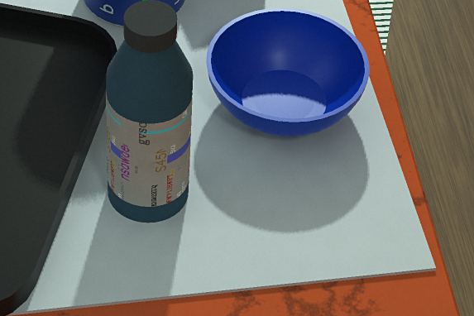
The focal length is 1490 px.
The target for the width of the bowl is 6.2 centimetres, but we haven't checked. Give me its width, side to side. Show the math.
Depth ≈ 95.4 cm
Edge pixels: (208, 72), (369, 72)
Apparent size = 369 − 208 = 161 px
Actual size = depth × apparent size ÷ focal length = 95.4 × 161 ÷ 1490 = 10.3 cm
